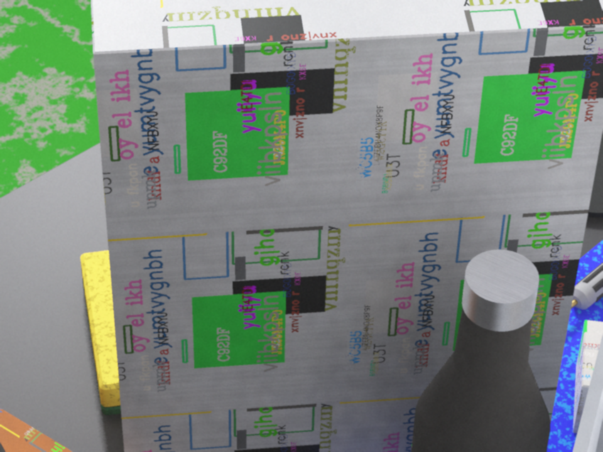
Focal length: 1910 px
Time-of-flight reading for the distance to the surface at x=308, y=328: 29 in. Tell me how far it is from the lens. 29 in
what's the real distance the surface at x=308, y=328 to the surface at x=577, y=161 4.9 in
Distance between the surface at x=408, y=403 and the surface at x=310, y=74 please 7.3 in
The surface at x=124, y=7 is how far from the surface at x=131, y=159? 2.1 in
